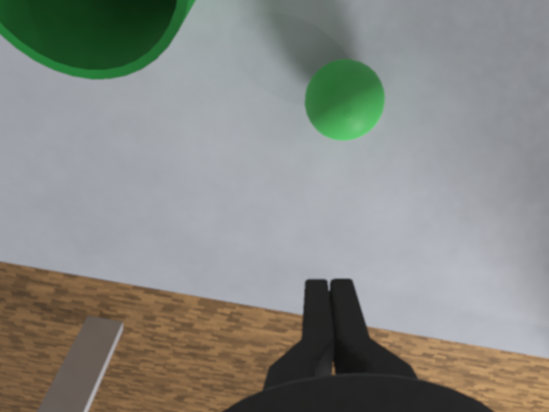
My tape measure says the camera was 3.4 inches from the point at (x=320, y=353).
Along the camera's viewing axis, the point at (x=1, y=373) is 52.8 inches out.
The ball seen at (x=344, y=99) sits 6 inches from the camera.
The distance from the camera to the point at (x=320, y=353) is 3.4 inches.
